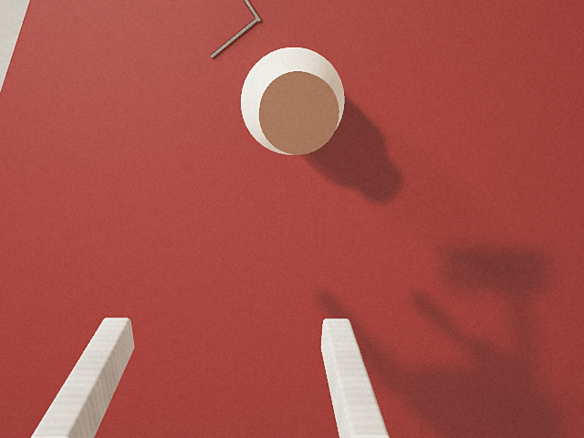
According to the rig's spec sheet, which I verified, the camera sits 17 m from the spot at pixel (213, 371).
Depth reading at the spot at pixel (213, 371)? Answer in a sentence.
It looks closer to 0.362 m, so I'd double-check that 17 m.
